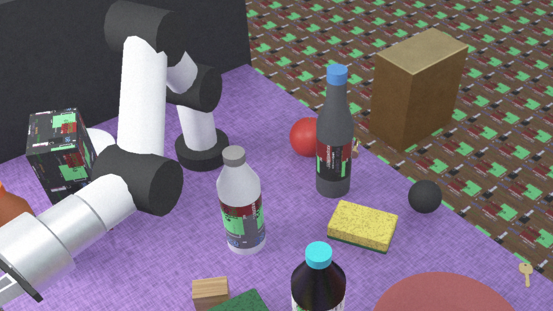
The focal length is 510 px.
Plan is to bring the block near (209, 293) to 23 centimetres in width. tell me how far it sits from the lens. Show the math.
Physical size ≈ 5.1 cm
Edge pixels: (192, 297), (230, 292)
Size in pixels = √((230 − 192)² + (297 − 292)²) = 38 px
Distance = focal length × physical size ÷ size in pixels = 510 × 5.1 ÷ 38 = 68.4 cm
